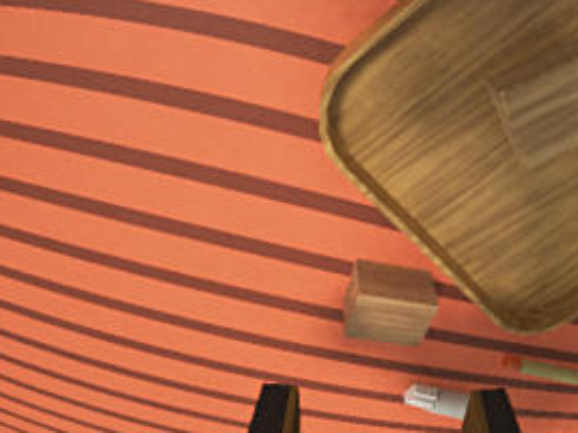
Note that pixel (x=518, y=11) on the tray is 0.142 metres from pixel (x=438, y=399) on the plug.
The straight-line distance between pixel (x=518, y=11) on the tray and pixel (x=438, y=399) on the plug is 0.142 metres.
